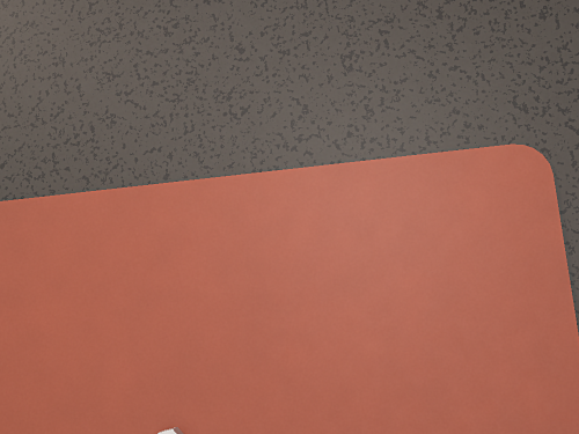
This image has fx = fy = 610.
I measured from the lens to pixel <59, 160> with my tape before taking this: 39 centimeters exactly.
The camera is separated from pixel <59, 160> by 39 centimeters.
